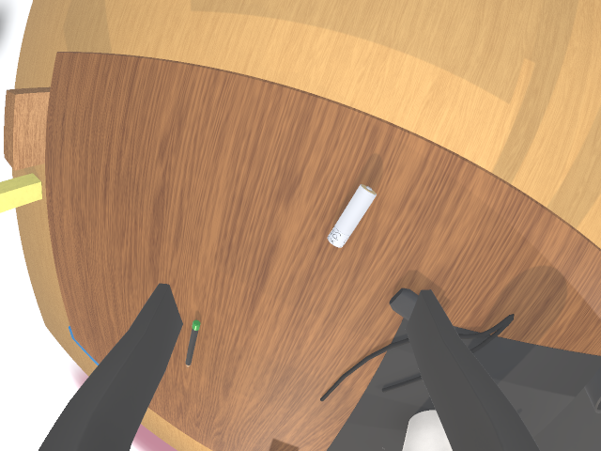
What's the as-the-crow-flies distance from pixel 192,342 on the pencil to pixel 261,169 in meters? 0.244 m
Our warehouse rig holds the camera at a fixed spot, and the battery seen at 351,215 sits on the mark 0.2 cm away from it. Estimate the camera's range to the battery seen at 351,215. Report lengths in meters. About 0.201 m, going by the photo. Is 0.2 cm a typo?
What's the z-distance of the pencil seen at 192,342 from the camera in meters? 0.322 m
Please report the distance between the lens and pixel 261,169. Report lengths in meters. 0.228 m
